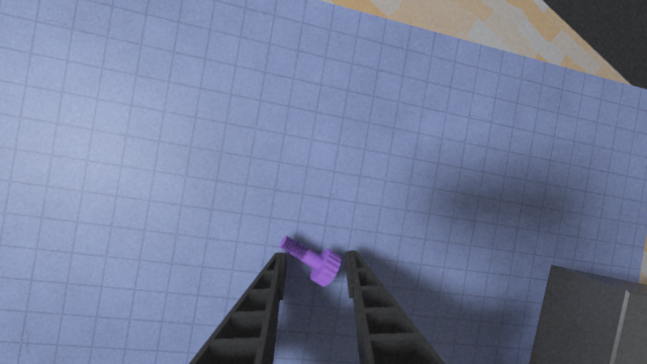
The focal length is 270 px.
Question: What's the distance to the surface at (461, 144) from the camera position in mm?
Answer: 129 millimetres

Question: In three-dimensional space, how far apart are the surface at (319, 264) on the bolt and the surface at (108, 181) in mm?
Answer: 91 millimetres

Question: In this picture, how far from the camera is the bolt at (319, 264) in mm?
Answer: 110 millimetres

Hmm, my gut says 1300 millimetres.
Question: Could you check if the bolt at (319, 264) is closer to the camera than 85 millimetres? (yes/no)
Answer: no

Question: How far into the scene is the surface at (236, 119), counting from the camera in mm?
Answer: 113 millimetres

